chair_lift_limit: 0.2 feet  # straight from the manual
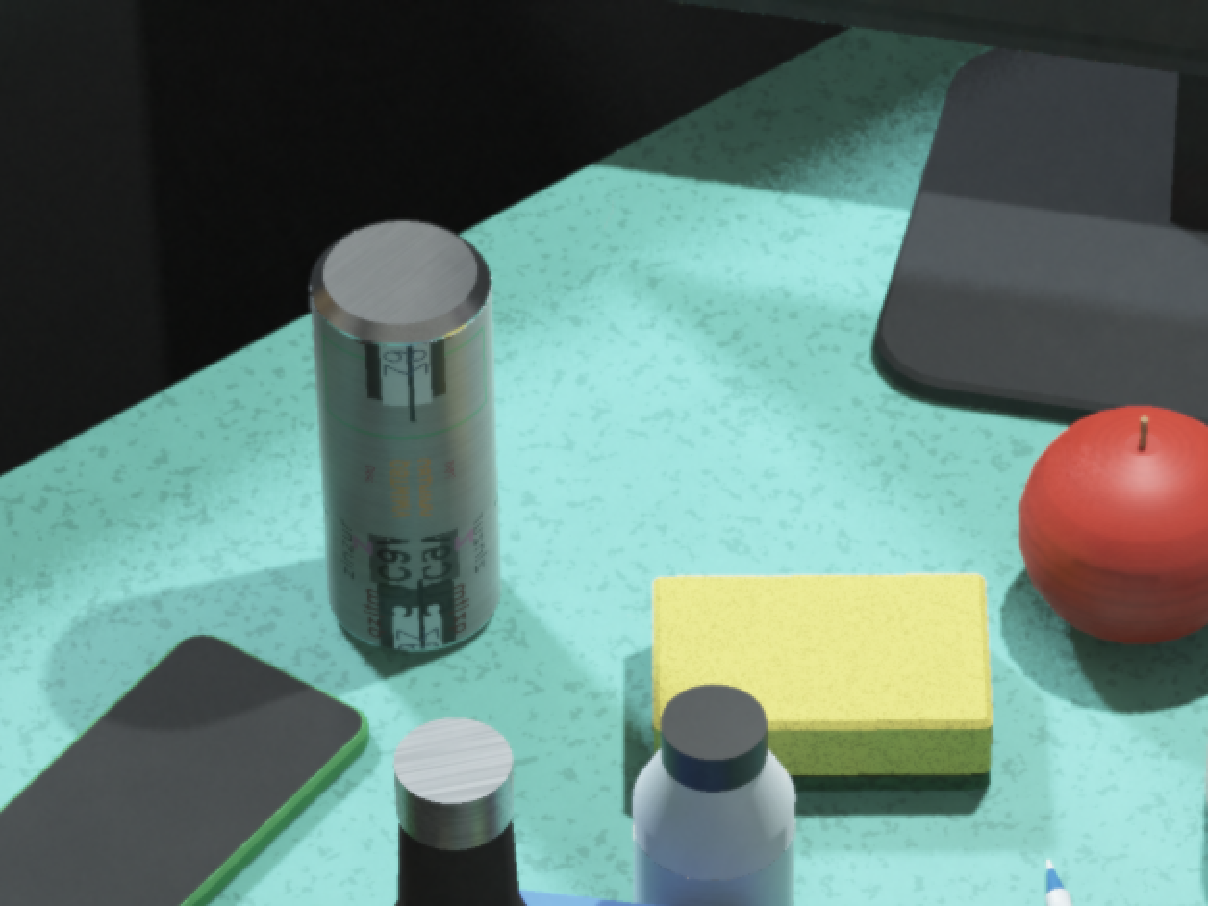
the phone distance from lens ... 6.7 feet
